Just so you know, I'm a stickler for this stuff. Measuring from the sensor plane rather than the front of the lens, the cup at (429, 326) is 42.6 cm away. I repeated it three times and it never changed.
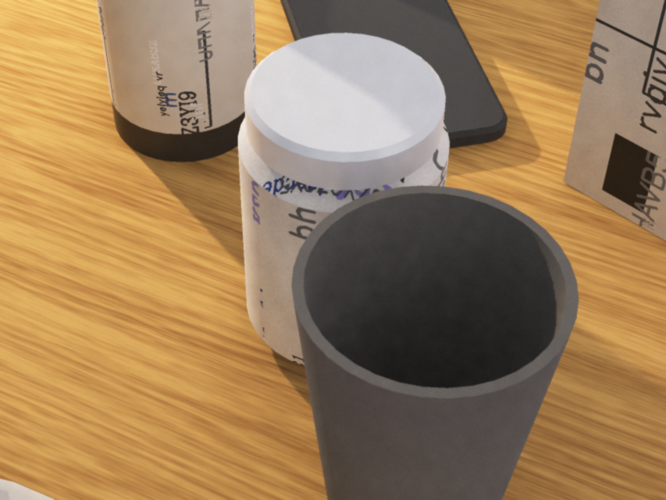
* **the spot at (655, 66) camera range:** 49.7 cm
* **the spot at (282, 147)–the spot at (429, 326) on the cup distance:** 8 cm
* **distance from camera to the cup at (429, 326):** 42.6 cm
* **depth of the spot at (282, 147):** 41.4 cm
